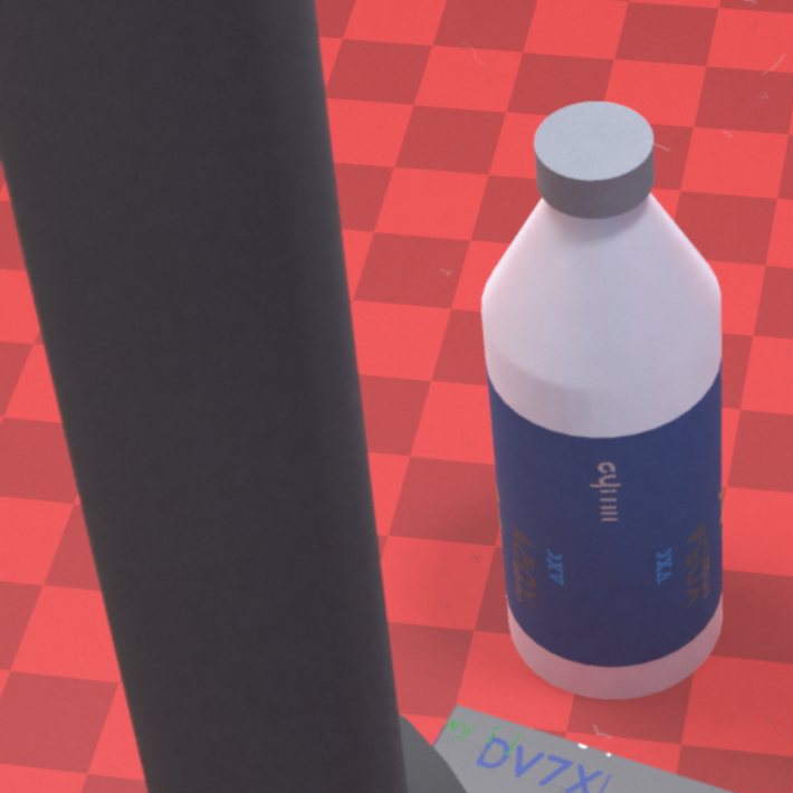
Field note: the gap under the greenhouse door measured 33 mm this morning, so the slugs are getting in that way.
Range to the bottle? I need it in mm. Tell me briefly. Approximately 750 mm.
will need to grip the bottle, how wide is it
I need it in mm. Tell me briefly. 62 mm or so.
